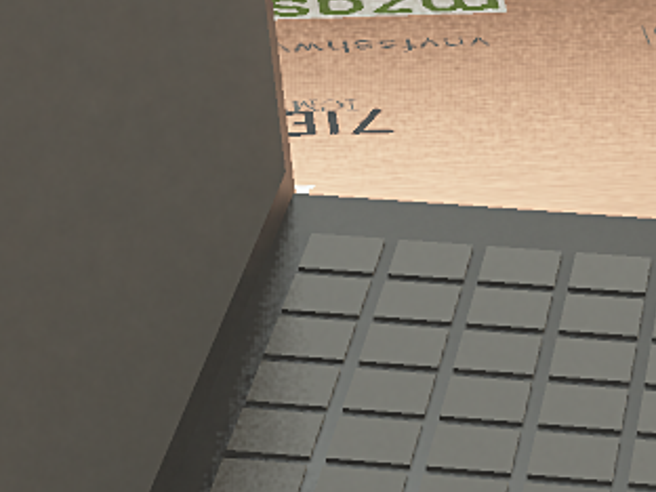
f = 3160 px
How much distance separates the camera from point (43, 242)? Point (43, 242) sits about 509 mm away.
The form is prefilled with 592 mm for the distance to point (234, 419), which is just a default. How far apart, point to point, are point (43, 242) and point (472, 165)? The distance is about 245 mm.
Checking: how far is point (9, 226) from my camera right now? About 491 mm from the camera.
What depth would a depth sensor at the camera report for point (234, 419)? I'd say 611 mm.
